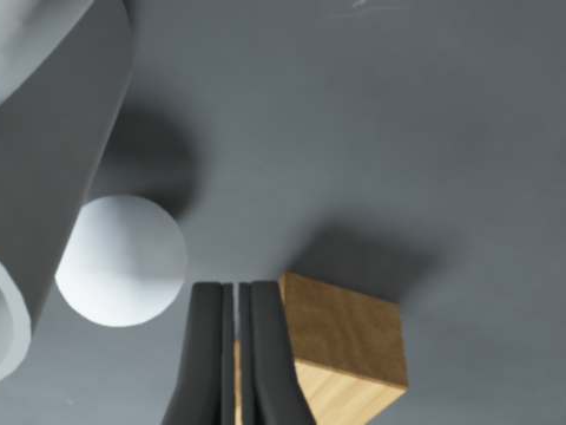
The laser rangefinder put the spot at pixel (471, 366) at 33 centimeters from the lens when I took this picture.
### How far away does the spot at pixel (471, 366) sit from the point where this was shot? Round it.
33 centimeters.

